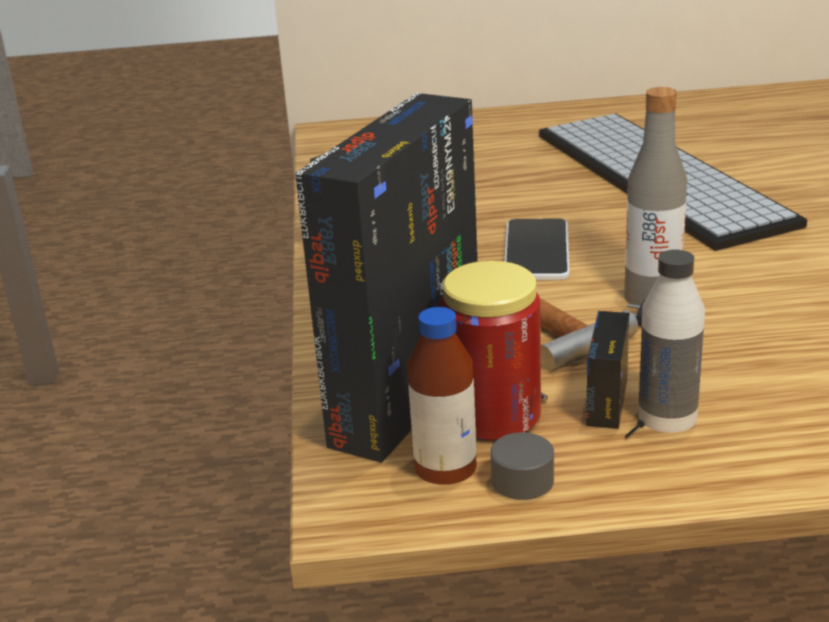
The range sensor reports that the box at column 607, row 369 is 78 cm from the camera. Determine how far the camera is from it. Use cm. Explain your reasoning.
Distance ≈ 78.0 cm (your figure)
No estimate is needed, so the answer is 78.0 cm.
